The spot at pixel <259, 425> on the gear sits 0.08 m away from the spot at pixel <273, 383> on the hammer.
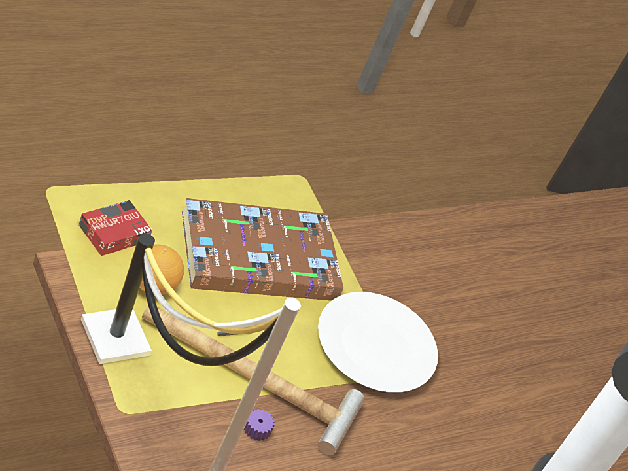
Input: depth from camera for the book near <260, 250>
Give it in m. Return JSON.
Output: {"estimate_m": 2.04}
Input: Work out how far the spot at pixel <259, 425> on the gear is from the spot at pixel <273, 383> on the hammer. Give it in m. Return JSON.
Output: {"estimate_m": 0.08}
